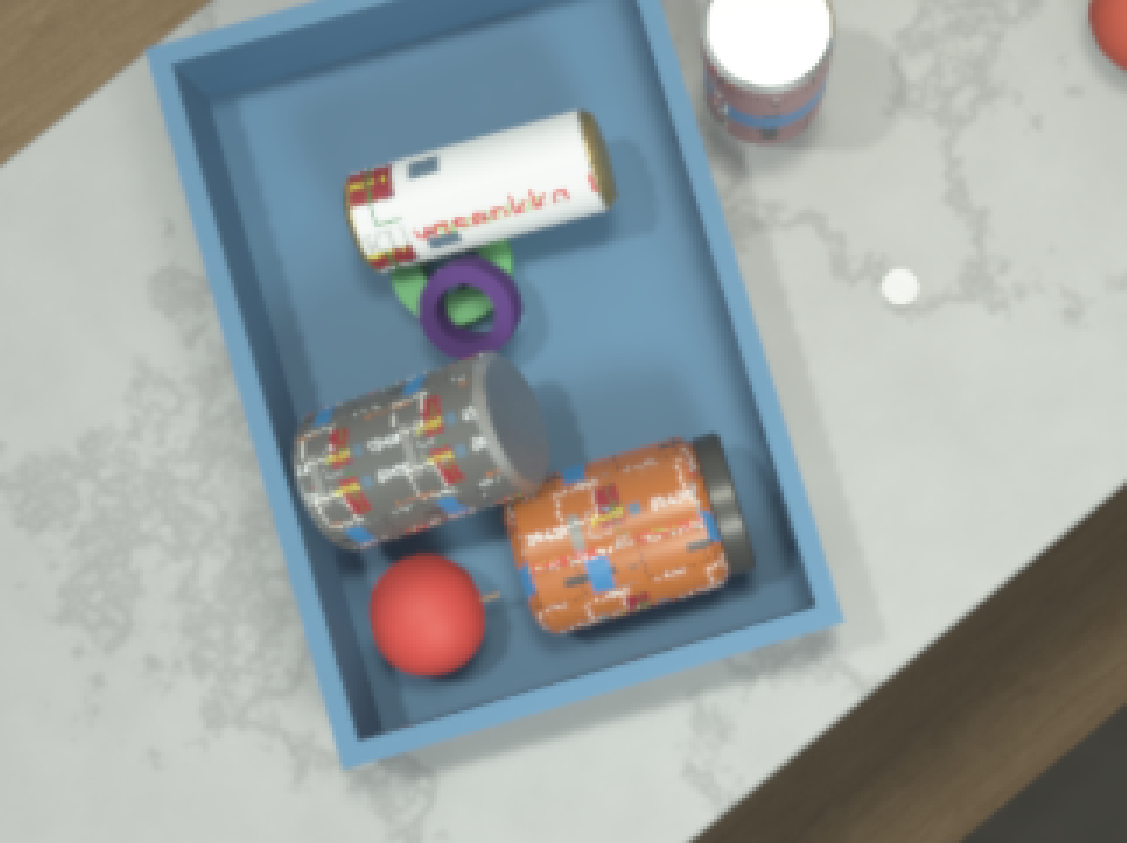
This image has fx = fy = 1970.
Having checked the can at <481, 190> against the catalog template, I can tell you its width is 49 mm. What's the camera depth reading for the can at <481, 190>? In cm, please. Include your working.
Physical span = 4.9 cm, as given
Endpoints: (465, 145), (492, 239)
Span in the image = sqrt((492 - 465)^2 + (239 - 145)^2) = 98 px
Distance from the camera = focal length * physical span / span in the image = 1970 * 4.9 / 98 = 98.5 cm
